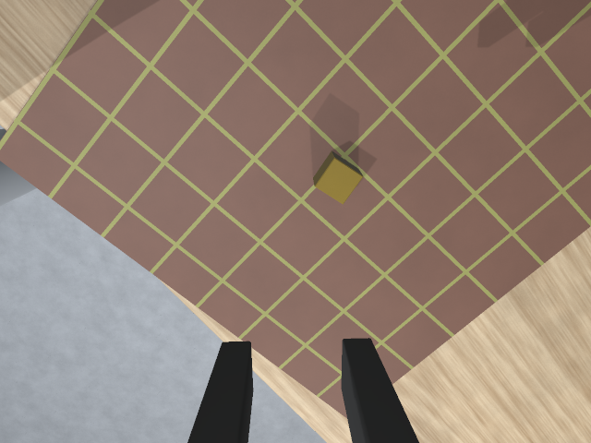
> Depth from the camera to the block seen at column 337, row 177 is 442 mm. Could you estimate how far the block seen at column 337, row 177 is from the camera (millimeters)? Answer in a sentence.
The z-distance from the camera to the block seen at column 337, row 177 is 442 mm.
